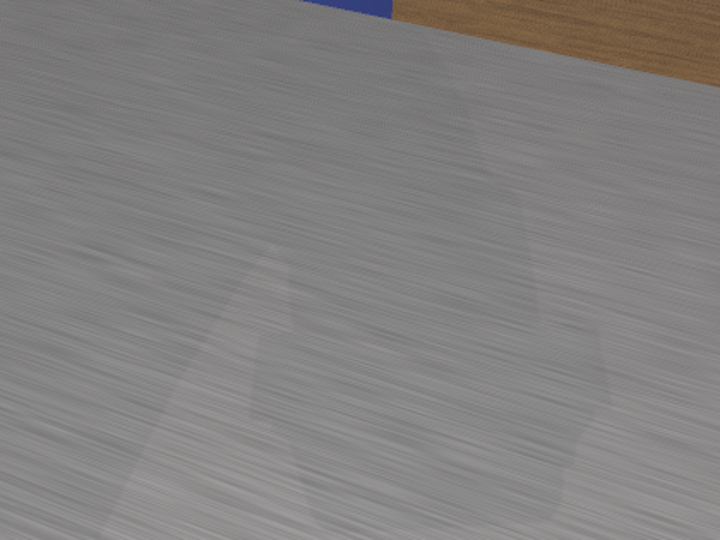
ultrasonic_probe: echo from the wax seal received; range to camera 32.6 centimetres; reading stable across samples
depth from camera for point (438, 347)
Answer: Around 28.9 centimetres
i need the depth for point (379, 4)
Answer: Around 206.5 centimetres
